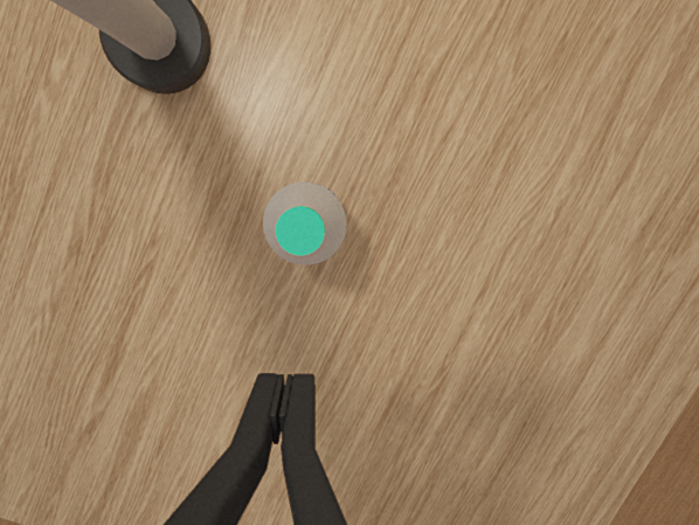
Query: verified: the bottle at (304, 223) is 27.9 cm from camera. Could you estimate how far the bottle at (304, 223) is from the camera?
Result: Depth: 27.9 cm.
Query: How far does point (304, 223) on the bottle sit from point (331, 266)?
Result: It comes to 19.4 cm.
